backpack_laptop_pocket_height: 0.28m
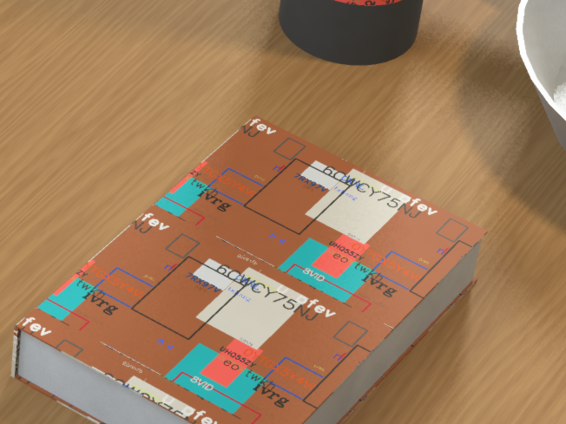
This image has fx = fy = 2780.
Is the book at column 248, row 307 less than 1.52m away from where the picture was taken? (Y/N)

Y

